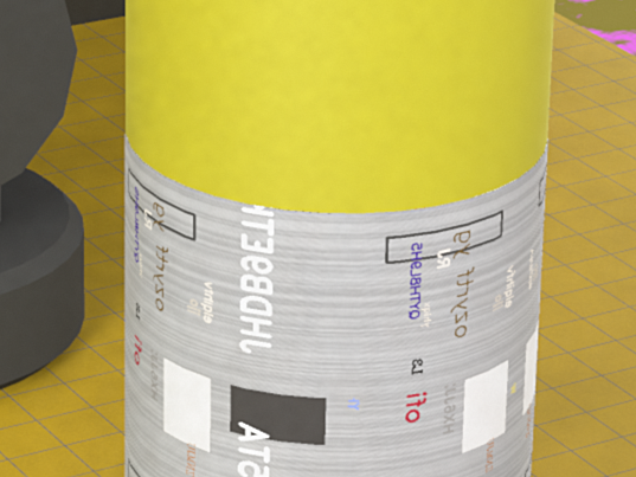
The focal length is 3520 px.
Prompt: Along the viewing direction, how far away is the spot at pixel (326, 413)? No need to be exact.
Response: 71 cm

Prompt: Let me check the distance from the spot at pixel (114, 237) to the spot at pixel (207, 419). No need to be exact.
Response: 34 cm

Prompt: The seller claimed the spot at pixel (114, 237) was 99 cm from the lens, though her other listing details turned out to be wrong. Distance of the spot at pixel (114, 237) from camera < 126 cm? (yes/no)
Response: Yes

